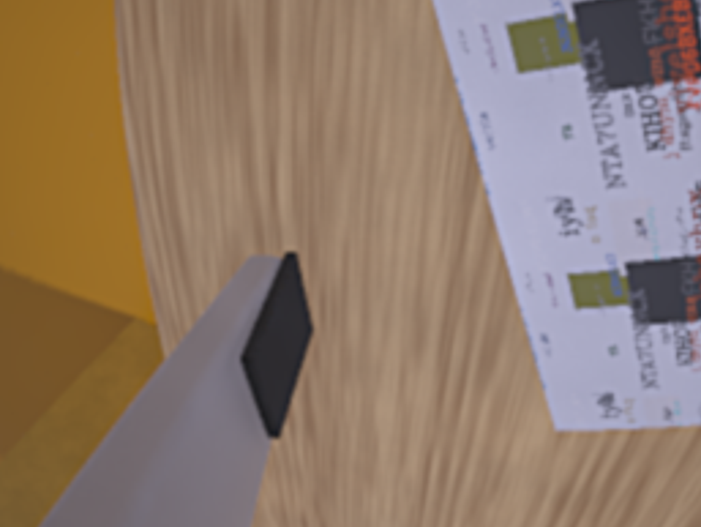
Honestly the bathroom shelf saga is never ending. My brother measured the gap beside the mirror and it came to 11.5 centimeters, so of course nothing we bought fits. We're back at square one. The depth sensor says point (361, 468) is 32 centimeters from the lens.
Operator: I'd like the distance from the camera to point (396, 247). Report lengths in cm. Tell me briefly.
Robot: Depth: 23 centimeters.
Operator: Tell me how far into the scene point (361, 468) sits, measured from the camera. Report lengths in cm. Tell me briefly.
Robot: Using the given value, 32 centimeters.
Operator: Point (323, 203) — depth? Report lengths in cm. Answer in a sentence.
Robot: The depth is 23.3 centimeters.
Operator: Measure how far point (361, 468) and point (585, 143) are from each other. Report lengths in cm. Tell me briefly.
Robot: 20.5 centimeters
